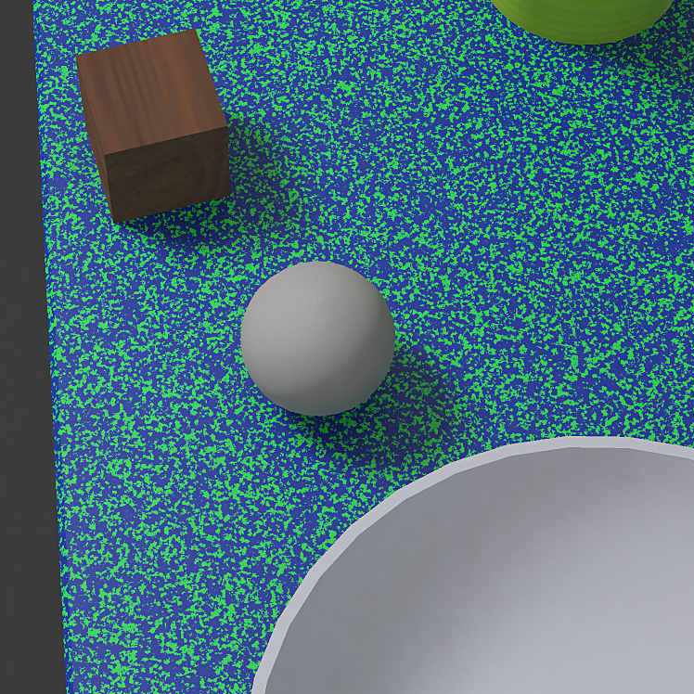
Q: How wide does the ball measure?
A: ~1.5 in
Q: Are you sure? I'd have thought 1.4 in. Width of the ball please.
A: ~1.5 in
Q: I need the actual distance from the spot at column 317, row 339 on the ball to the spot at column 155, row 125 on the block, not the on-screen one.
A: ~3.1 in
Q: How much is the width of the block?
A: ~1.4 in
